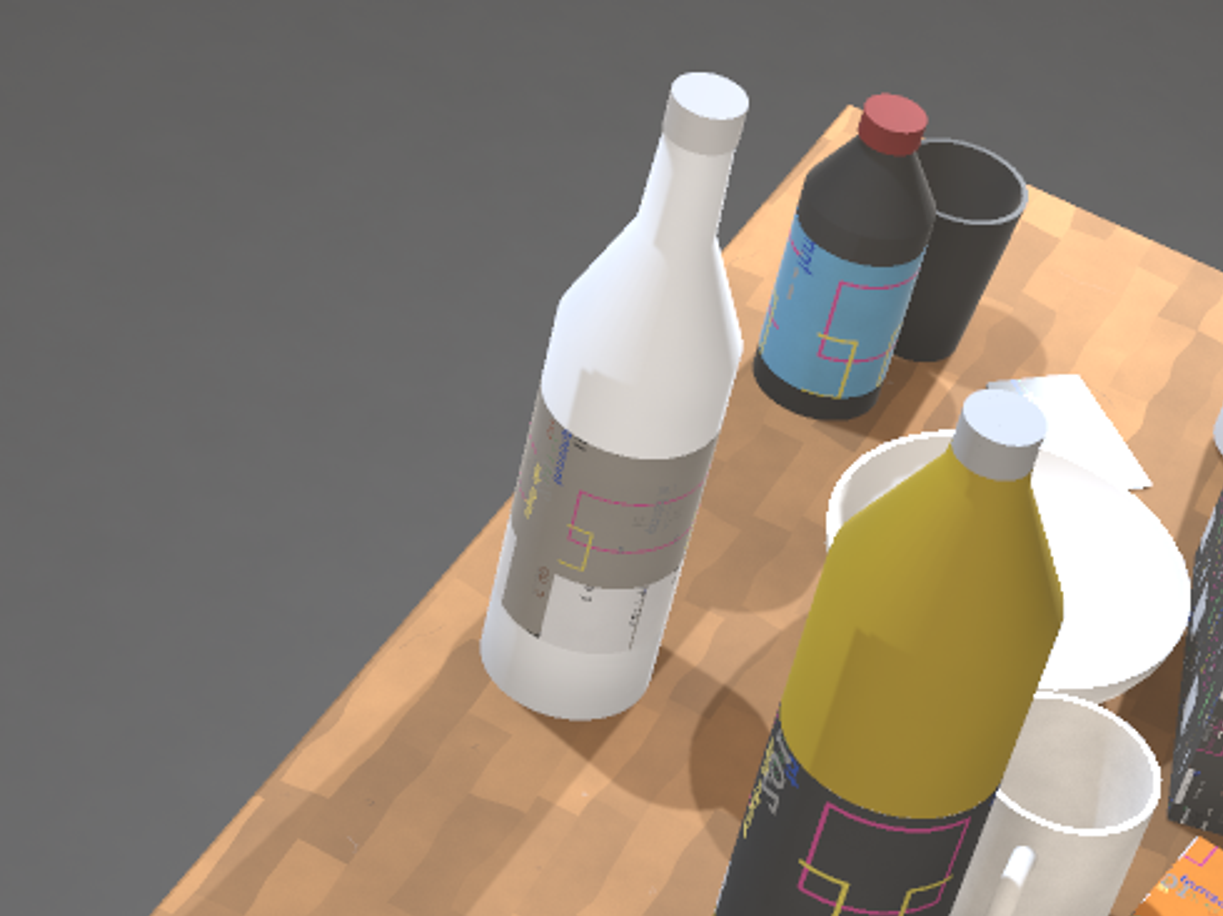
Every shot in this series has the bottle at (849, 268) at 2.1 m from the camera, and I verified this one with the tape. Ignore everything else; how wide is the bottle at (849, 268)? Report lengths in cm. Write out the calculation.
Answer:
Distance = 210.0 cm (as stated)
Edges: (789, 237), (916, 276)
Span in pixels = √((916 − 789)² + (276 − 237)²) = 133 px
Focal length ≈ 3410 px
Real span = distance × span in pixels / focal length = 210.0 × 133 / 3410 = 8.2 cm
